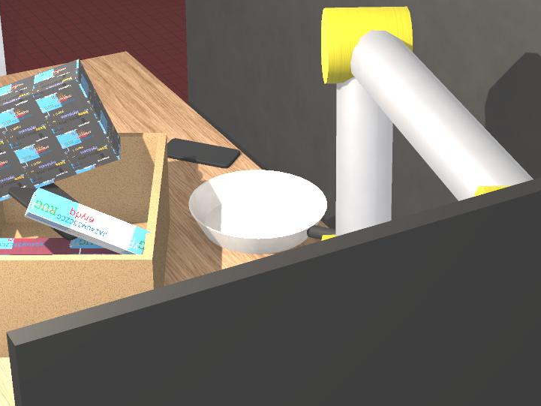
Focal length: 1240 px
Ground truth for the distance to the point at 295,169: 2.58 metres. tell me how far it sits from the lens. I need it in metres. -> 2.58
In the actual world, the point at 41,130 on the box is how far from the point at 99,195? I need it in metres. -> 0.24
